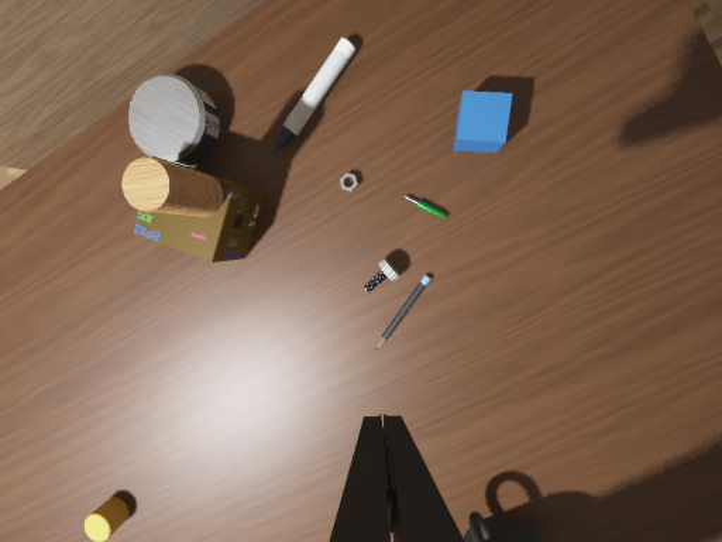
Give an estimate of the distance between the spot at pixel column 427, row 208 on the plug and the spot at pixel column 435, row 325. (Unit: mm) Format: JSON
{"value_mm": 117}
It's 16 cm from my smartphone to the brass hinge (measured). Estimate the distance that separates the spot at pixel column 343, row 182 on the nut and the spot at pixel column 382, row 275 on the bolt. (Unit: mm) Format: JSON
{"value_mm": 101}
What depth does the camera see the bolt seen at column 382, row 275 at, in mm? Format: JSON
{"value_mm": 372}
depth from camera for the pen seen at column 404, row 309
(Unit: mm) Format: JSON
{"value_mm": 379}
